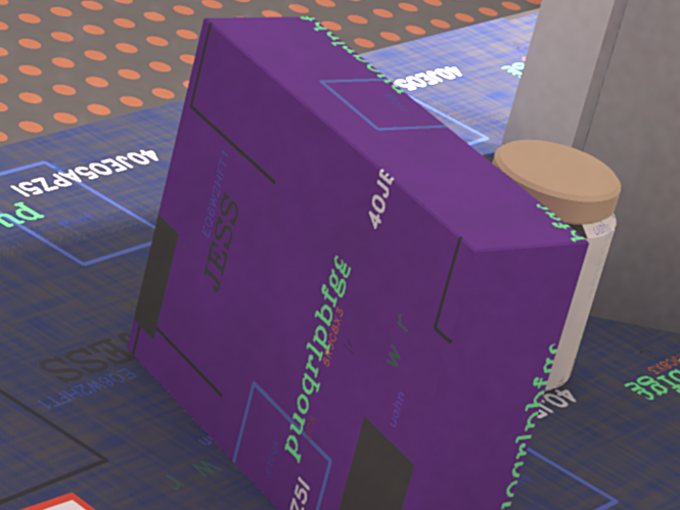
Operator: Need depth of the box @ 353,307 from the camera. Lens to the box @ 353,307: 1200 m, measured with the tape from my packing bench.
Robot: Roughly 1160 millimetres. The 1200 m figure must have the wrong number or unit.
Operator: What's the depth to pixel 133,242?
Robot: 1412 millimetres
